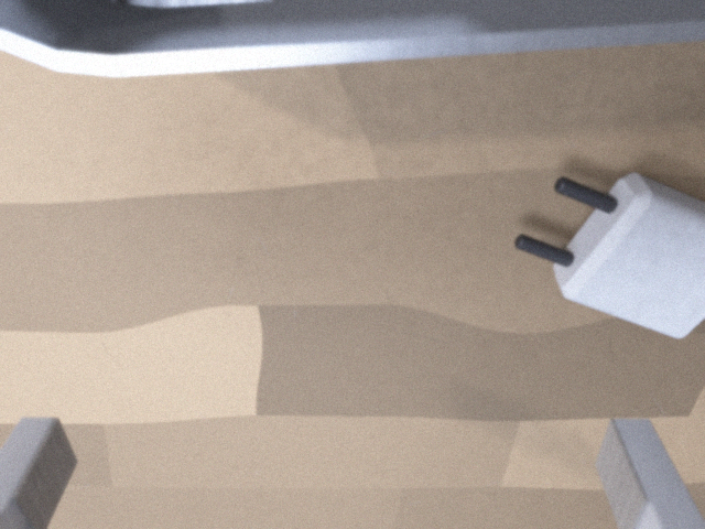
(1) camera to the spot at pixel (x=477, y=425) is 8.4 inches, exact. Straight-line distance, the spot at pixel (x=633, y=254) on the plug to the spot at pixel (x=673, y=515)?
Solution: 2.9 inches
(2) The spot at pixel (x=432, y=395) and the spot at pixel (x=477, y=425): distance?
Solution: 0.9 inches
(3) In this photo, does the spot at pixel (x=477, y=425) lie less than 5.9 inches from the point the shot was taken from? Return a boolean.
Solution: False
